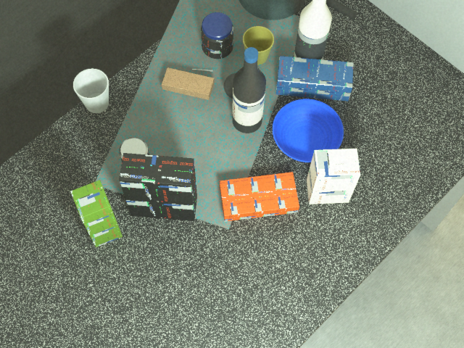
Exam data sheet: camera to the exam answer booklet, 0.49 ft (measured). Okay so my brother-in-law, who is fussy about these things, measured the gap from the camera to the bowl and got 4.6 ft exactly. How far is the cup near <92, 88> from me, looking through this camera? ~4.7 ft
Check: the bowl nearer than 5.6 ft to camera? yes
